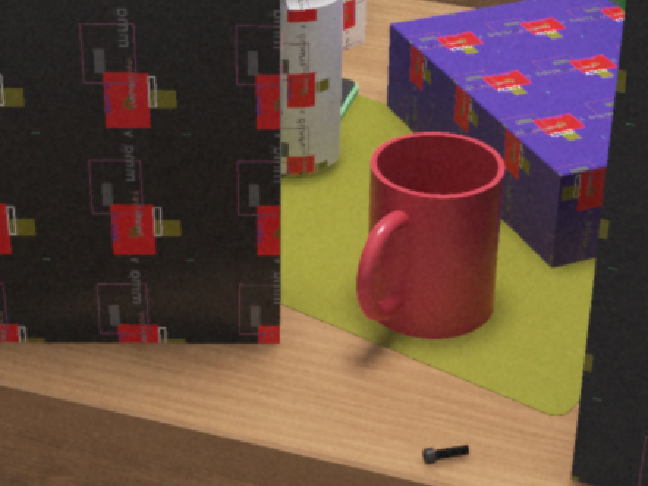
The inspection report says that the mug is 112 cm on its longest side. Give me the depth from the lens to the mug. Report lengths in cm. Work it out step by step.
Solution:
112 cm can't be right, so I'll go by the picture.
Actual size ≈ 11.2 cm
Edge pixels: (421, 336), (438, 133)
Size in pixels = √((438 - 421)² + (336 - 133)²) = 204 px
Focal length ≈ 1610 px
Depth = focal length · actual size / size in pixels = 1610 · 11.2 / 204 = 88.4 cm
